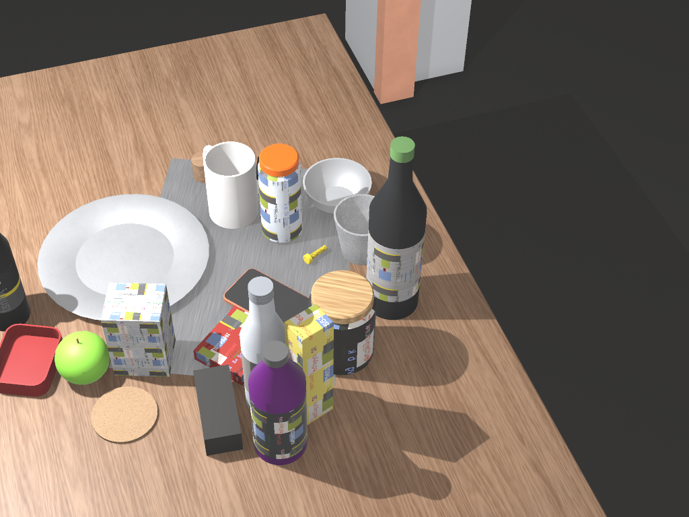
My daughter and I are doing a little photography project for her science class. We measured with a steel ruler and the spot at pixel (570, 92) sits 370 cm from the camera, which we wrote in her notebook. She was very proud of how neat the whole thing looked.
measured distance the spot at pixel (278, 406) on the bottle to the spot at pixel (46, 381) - 40 cm
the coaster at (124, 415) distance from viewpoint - 163 cm
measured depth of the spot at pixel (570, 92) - 370 cm
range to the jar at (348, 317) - 158 cm
